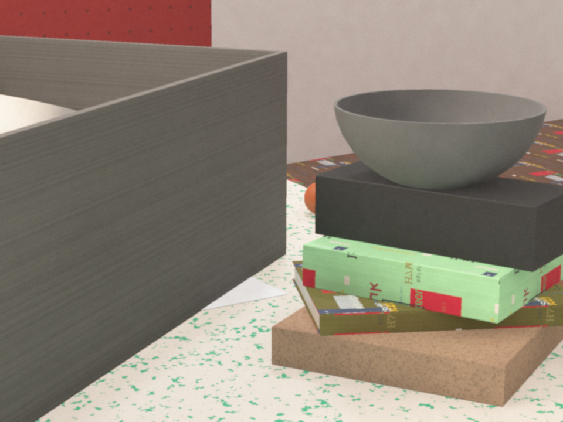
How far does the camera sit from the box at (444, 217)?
Looks like 1.08 m.
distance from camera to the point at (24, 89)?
I'd estimate 1.49 m.
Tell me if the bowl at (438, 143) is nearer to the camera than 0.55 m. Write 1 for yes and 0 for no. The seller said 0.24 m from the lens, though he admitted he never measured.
0
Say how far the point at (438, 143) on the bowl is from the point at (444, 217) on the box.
Roughly 0.07 m.
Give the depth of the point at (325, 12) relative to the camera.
Roughly 5.02 m from the viewpoint.
